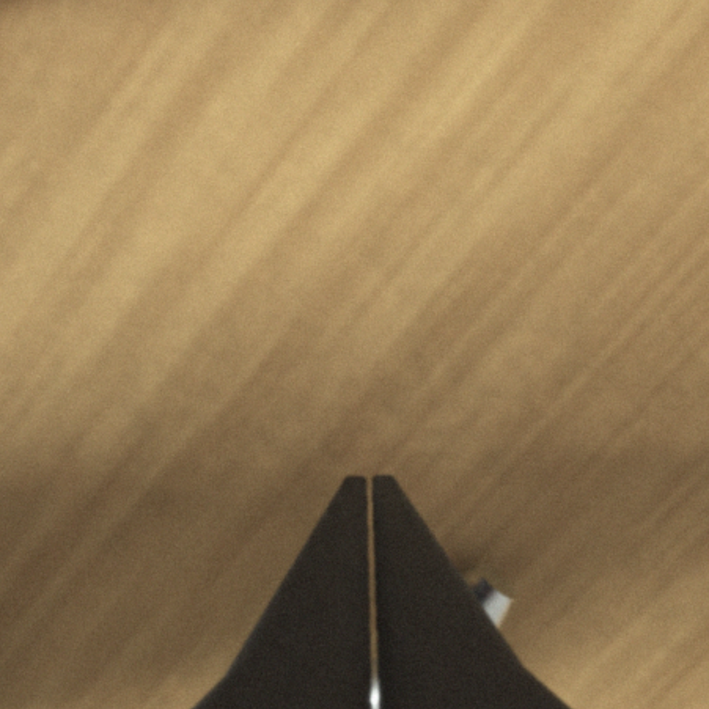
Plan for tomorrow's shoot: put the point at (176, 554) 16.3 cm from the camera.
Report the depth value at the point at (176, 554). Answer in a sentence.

The z-distance from the camera to the point at (176, 554) is 12.3 cm.

